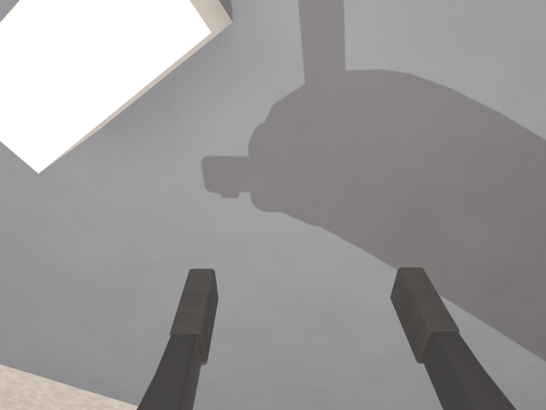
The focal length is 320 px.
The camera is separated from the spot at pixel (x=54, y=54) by 3.8 inches.
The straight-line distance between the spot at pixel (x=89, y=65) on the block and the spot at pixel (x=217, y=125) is 2.6 inches.
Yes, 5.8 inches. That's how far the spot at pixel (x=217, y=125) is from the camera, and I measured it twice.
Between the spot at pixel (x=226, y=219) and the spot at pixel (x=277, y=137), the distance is 2.2 inches.
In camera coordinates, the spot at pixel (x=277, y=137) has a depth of 5.9 inches.
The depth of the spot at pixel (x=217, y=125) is 5.8 inches.
